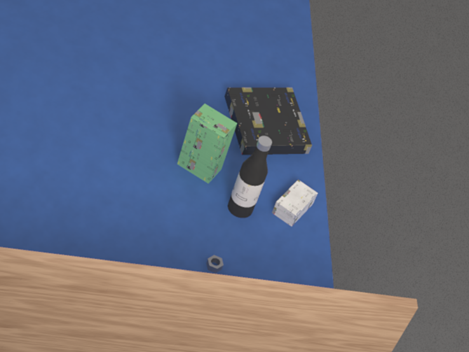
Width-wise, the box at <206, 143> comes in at 0.3 feet.
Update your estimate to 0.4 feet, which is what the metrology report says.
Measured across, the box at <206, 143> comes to 0.4 feet.
